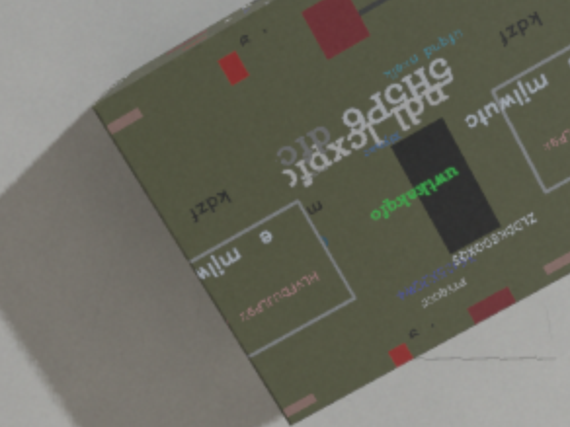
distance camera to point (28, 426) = 25.8 centimetres
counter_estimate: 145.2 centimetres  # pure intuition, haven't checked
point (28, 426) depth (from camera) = 25.8 centimetres
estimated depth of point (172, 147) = 19.4 centimetres
